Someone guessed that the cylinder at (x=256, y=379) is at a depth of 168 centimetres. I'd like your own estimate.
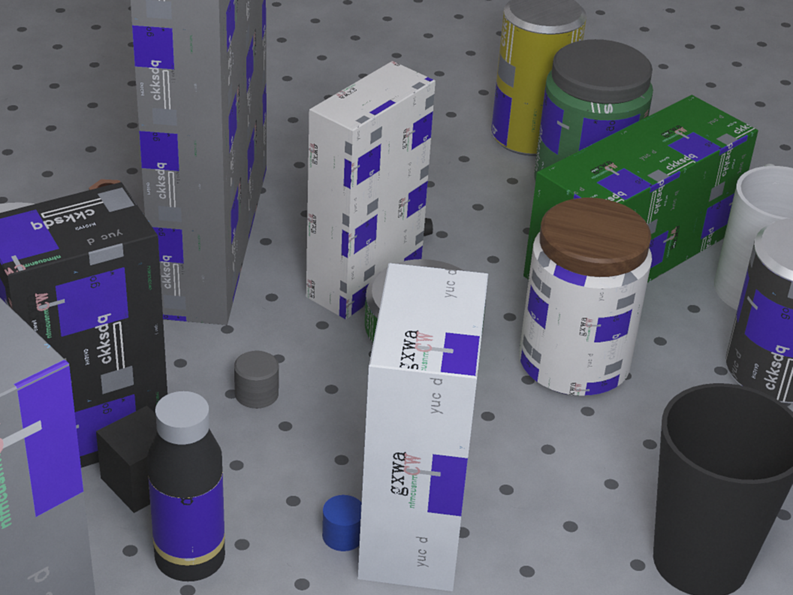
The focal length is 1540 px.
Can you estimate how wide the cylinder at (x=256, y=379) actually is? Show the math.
Depth ~ 103.3 cm
Opposite edges: (234, 379), (278, 379)
Apparent size = 278 - 234 = 44 px
Real size = depth * apparent size / focal length = 103.3 * 44 / 1540 = 3.0 cm
